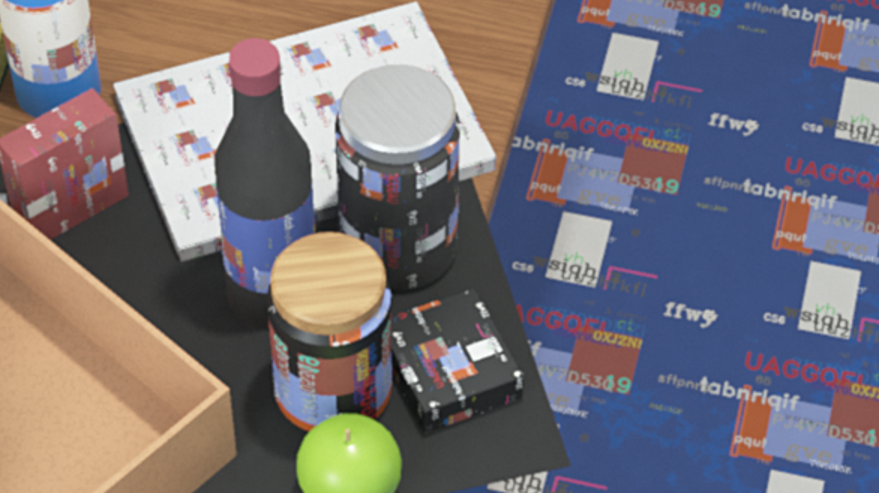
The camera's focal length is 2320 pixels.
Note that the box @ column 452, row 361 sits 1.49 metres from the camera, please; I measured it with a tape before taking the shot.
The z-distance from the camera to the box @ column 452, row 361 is 1.49 metres.
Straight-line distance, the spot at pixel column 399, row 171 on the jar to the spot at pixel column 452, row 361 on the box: 0.13 metres.
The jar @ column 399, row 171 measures 0.08 metres across.
